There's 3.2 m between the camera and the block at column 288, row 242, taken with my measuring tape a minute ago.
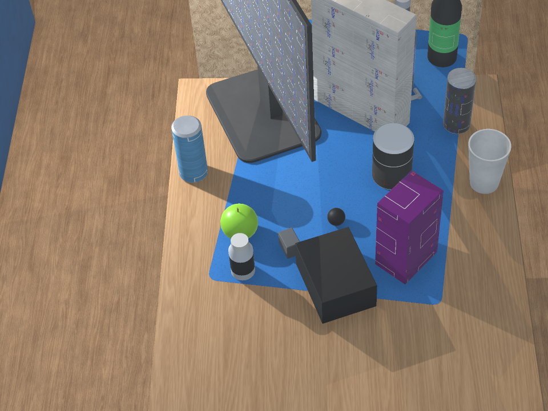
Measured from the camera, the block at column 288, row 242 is 3.2 m away.
